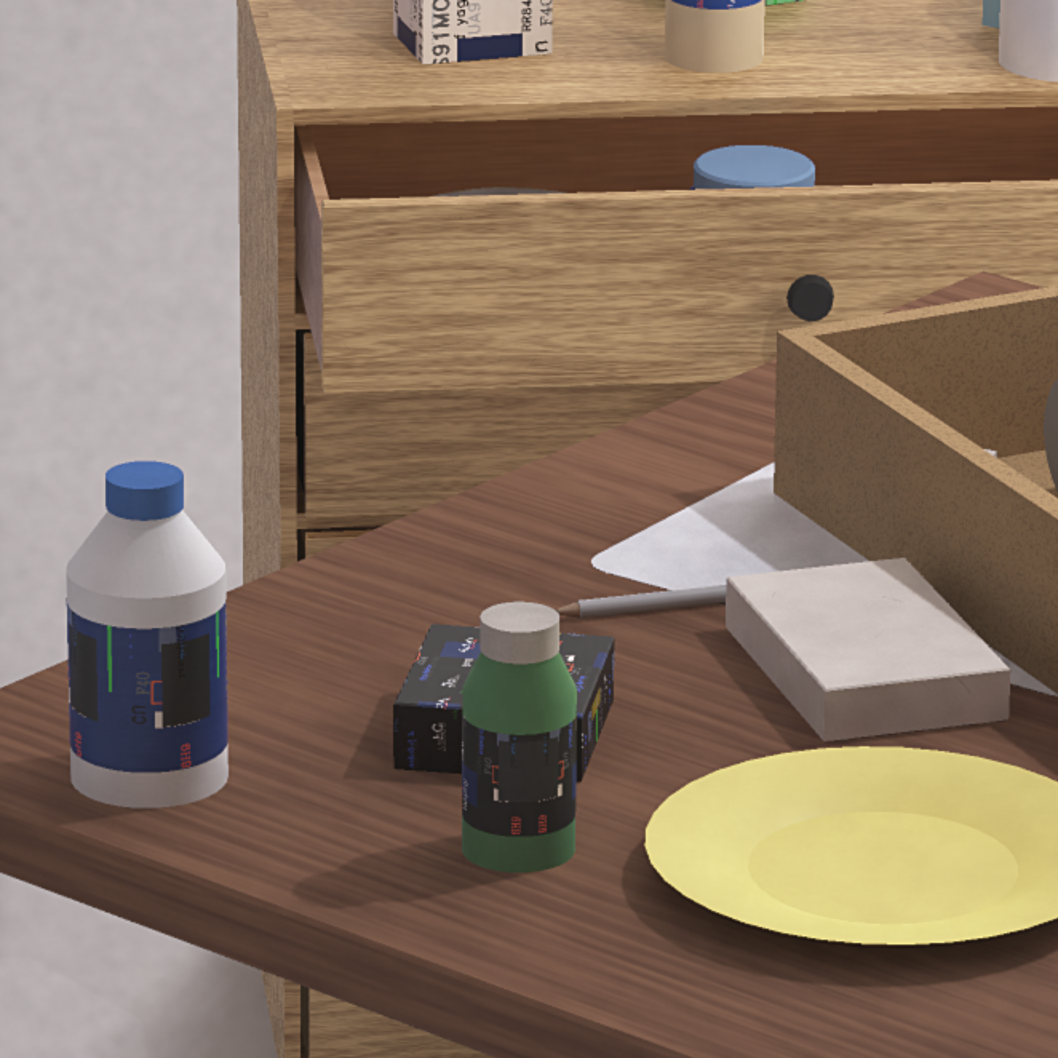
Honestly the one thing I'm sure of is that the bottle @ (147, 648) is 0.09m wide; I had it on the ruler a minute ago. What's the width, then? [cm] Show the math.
True span = 9.0 cm (as stated)
So the width is 9.0 cm.
